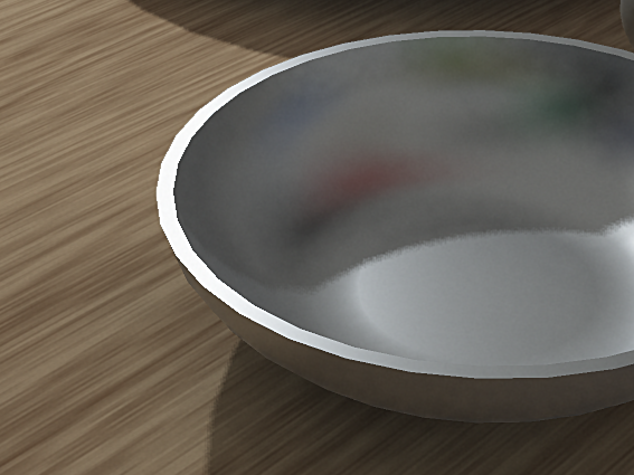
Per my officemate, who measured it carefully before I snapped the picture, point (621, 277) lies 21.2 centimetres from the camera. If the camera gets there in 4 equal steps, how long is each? 5.3 centimetres
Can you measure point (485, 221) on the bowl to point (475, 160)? ~1.4 centimetres
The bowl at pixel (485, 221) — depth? ~22.5 centimetres
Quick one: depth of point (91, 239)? ~22.9 centimetres
